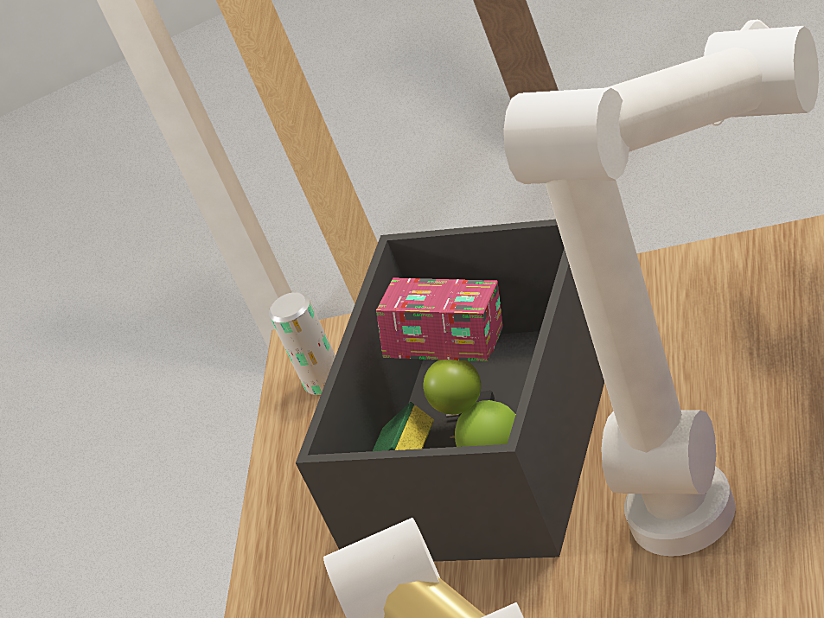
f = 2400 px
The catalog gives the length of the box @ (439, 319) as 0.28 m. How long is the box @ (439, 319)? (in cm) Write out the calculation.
True size = 28.0 cm (as stated)
So the length is 28.0 cm.
